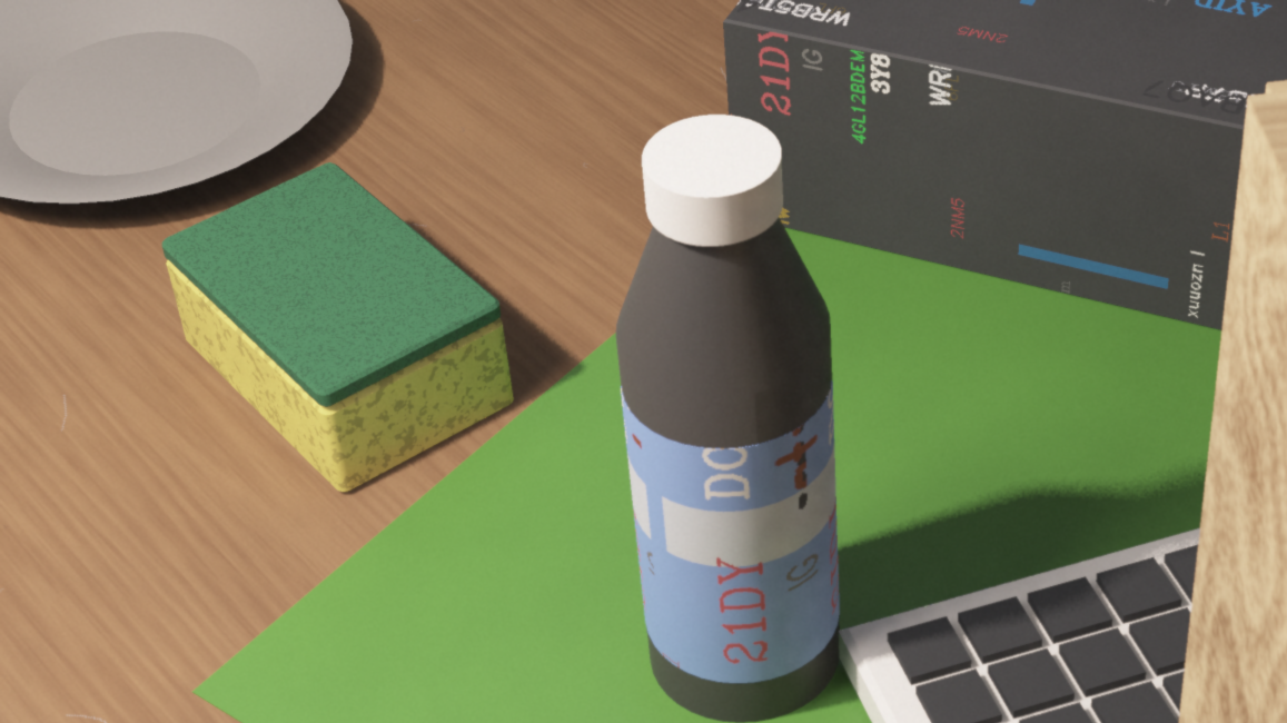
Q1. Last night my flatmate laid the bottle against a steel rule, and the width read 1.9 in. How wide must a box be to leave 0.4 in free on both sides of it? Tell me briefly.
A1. That would be 2.7 in.

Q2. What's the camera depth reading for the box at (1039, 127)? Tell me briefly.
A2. The box at (1039, 127) is at a depth of 27.6 in.

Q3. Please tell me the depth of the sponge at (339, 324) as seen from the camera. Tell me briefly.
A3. Measured from the camera, the sponge at (339, 324) is 27 in away.

